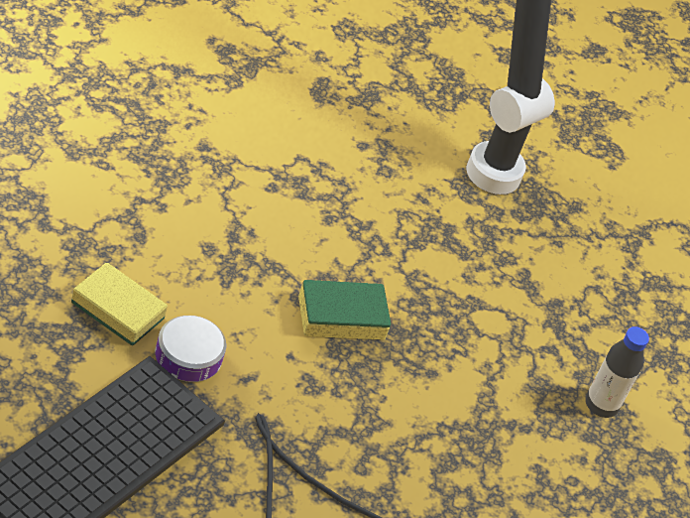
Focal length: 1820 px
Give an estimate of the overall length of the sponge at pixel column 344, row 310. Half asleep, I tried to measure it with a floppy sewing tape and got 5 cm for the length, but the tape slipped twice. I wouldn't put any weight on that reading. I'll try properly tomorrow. ~12 cm
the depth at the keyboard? ~215 cm
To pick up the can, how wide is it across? ~8 cm
